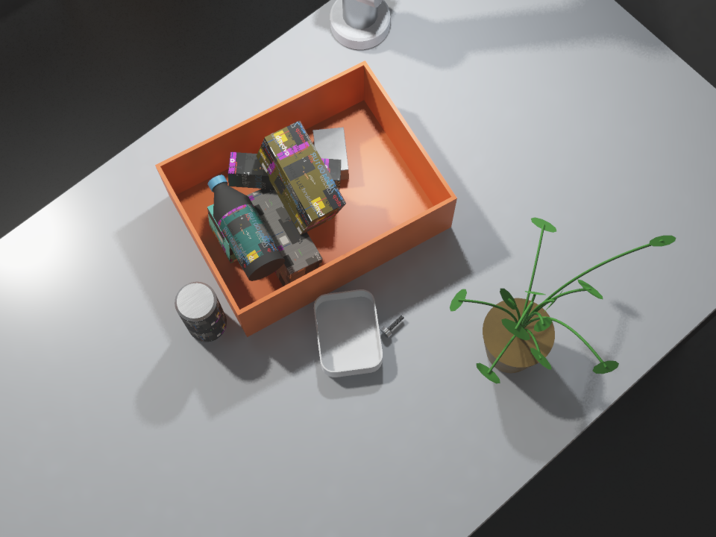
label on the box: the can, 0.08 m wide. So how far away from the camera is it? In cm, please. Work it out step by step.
Real size = 8.0 cm (your figure)
Edge pixels: (183, 320), (219, 302)
Size in the image = √((219 - 183)² + (320 - 302)²) = 40 px
Focal length ≈ 960 px
Depth = focal length · real size / size in the image = 960 · 8.0 / 40 = 192.0 cm
